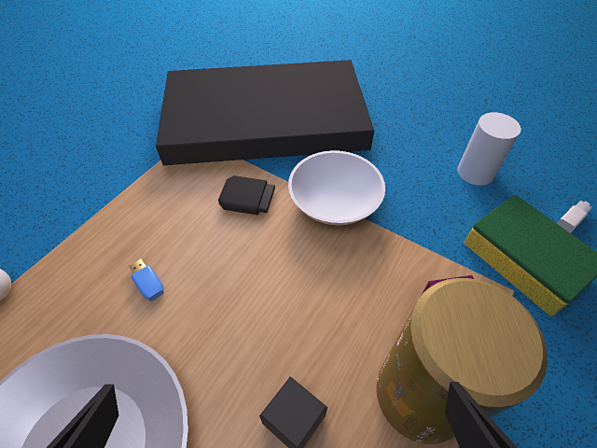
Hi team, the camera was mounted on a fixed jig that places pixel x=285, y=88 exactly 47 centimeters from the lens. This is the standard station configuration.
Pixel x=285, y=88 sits 47 centimeters from the camera.
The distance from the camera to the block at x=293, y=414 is 26 centimeters.
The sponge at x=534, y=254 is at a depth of 33 centimeters.
